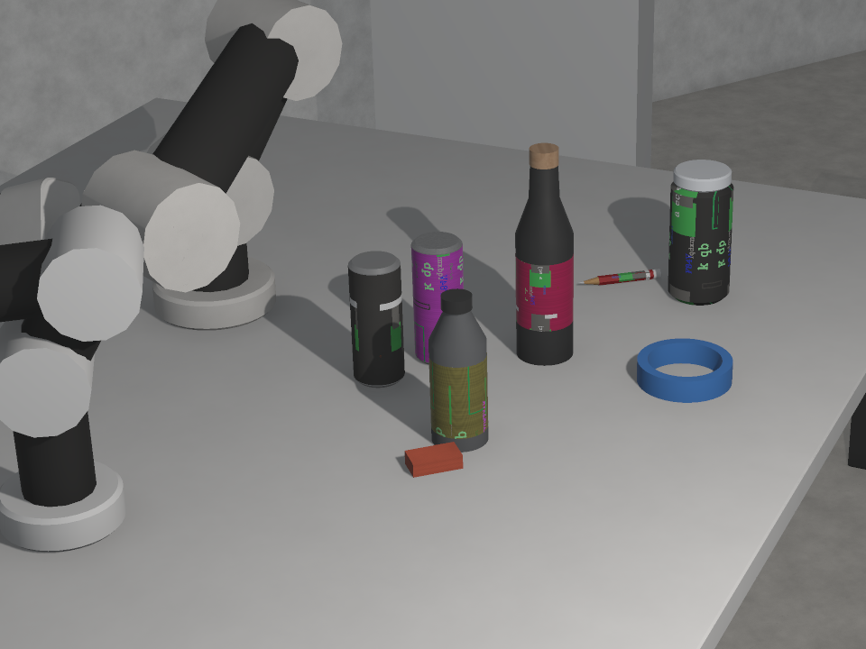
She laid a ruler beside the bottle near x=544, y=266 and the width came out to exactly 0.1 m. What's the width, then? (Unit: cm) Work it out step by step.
Physical size ≈ 10.0 cm, as given
There's nothing to calculate: the width is 10.0 cm.
